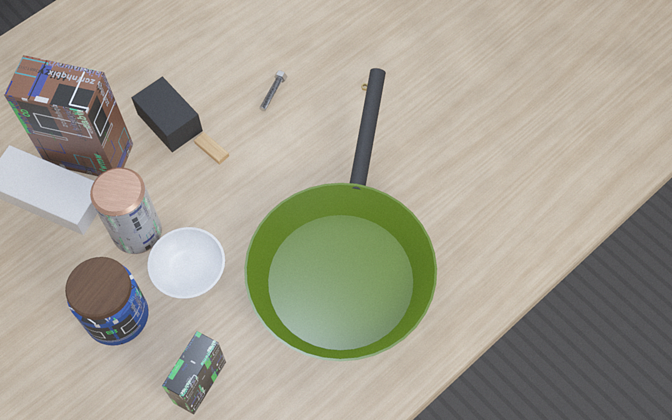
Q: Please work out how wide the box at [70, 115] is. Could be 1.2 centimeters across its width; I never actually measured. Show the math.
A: Distance ~ 115.7 cm
Edges: (9, 103), (127, 130)
Span in the image = sqrt((127 - 9)**2 + (130 - 103)**2) = 121 px
Focal length ~ 900 px
Physical span = distance * span in the image / focal length = 115.7 * 121 / 900 = 15.6 cm
